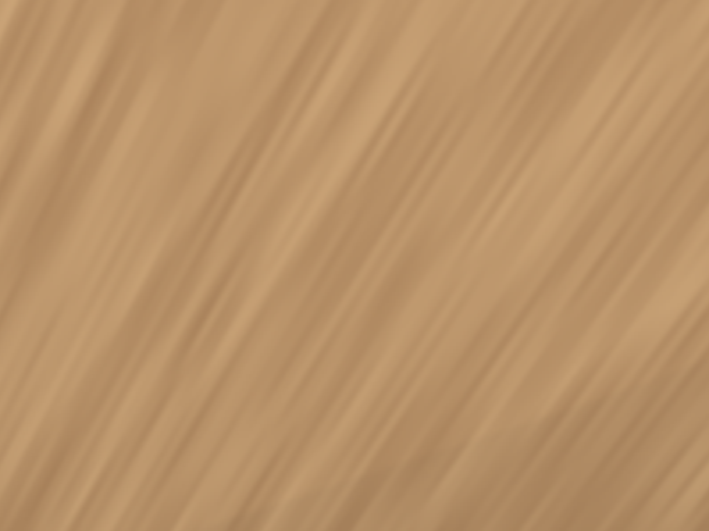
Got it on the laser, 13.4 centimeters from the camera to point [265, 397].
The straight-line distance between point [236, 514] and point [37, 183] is 3.6 centimeters.
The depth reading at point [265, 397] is 13.4 centimeters.
